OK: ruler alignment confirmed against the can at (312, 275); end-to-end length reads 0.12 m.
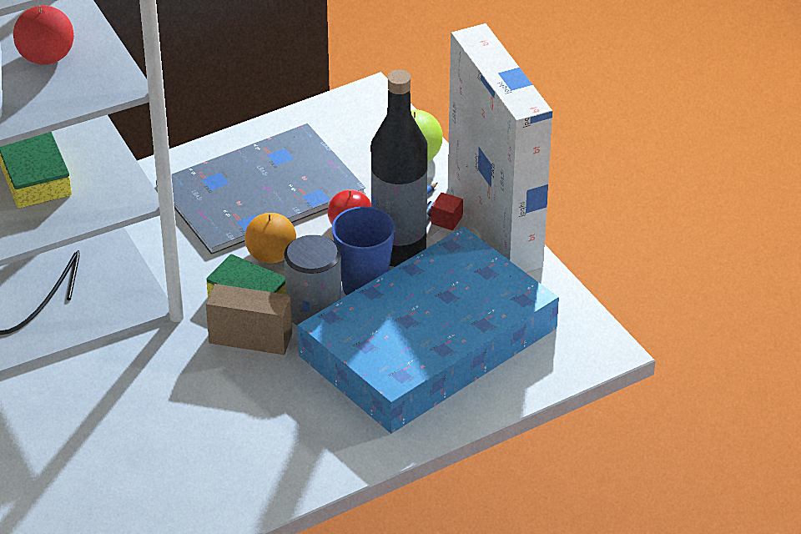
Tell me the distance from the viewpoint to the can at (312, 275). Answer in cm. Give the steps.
Actual span = 12.0 cm (given)
Opposite edges: (311, 234), (315, 313)
Span in the image = sqrt((315 - 311)^2 + (313 - 234)^2) = 79 px
Focal length: about 2290 px
Depth = focal length * actual span / span in the image = 2290 * 12.0 / 79 = 347.8 cm
